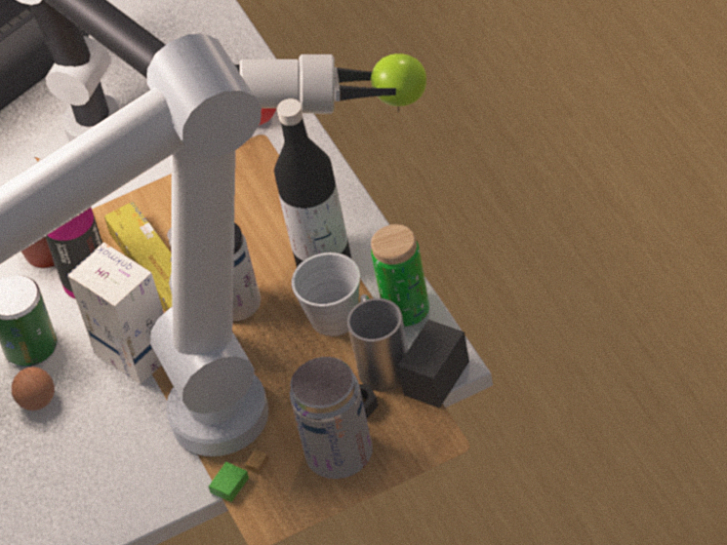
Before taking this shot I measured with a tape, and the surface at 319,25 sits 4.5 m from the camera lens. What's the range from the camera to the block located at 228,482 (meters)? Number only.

3.07

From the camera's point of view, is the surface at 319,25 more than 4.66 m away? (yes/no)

no

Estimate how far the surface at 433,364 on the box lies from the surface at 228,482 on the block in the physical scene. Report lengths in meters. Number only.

0.27

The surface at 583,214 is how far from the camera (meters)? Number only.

4.16

